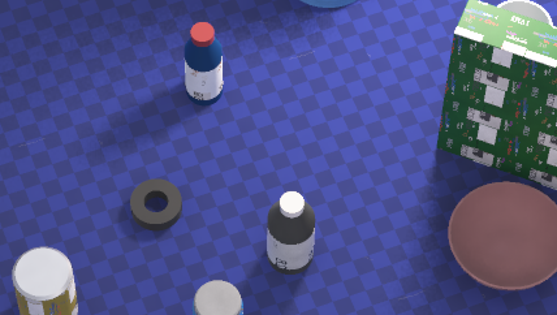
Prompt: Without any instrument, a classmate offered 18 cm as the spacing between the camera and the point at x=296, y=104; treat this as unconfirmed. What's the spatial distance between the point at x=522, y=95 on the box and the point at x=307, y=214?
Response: 30 cm

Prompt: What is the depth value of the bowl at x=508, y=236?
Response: 280 cm

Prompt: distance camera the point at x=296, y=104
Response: 290 cm

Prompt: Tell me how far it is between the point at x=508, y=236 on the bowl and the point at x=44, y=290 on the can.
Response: 61 cm

